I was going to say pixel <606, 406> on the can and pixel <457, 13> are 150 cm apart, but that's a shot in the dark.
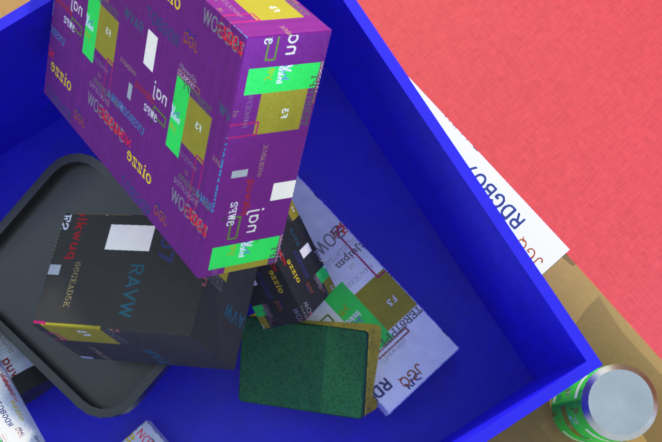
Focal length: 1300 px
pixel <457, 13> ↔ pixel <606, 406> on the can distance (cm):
110.9
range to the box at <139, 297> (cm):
84.7
